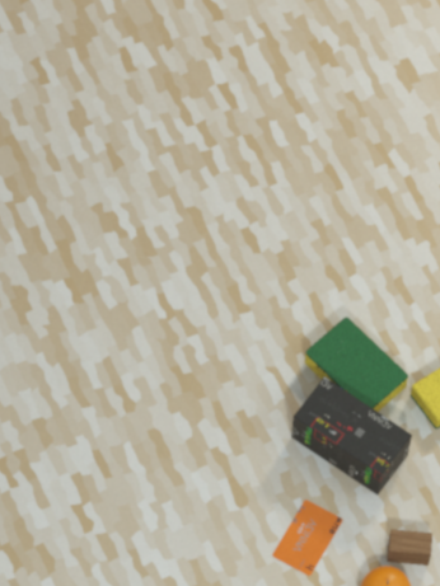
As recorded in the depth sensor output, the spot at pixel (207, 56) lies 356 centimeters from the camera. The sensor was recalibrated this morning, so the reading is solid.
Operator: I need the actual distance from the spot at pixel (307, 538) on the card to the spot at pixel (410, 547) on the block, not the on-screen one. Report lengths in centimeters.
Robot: 13 centimeters
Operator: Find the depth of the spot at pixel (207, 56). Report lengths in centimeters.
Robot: 356 centimeters
